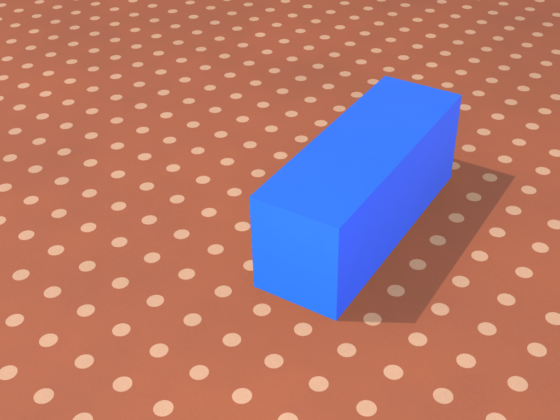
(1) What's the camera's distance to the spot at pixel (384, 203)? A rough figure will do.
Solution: The spot at pixel (384, 203) sits 24 centimeters from the camera.
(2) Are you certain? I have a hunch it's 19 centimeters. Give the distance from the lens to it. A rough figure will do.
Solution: The camera is separated from the spot at pixel (384, 203) by 24 centimeters.
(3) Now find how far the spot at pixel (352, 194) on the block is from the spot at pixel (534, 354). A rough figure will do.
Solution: From the spot at pixel (352, 194) on the block to the spot at pixel (534, 354) it is 7 centimeters.
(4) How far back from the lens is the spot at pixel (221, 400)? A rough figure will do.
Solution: Along the camera's viewing axis, the spot at pixel (221, 400) is 21 centimeters out.
